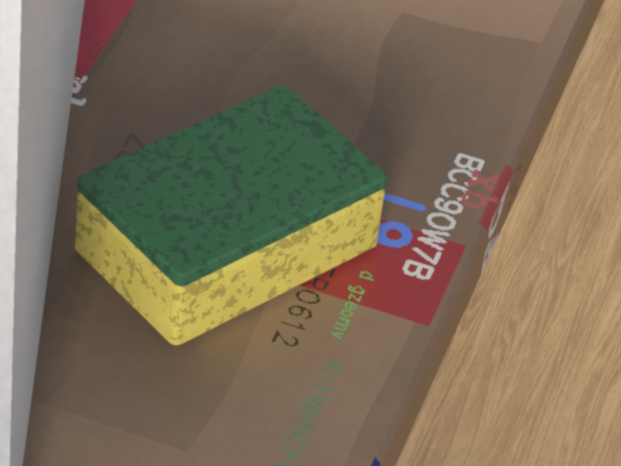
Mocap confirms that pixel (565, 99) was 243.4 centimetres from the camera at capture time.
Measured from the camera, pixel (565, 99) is 243.4 centimetres away.
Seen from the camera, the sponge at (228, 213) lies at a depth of 87.5 centimetres.
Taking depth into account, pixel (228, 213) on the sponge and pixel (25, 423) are 10 centimetres apart.
